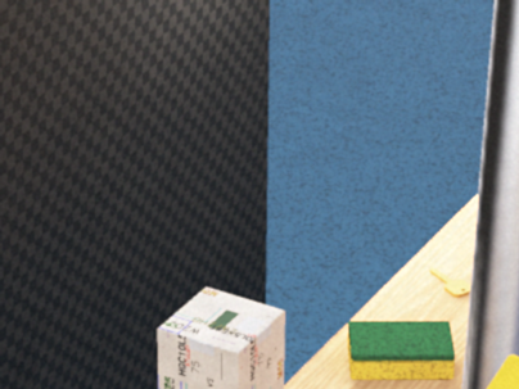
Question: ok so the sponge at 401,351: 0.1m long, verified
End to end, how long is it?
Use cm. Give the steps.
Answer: Real span ≈ 10.0 cm (as stated)
There's nothing to calculate: the length is 10.0 cm.
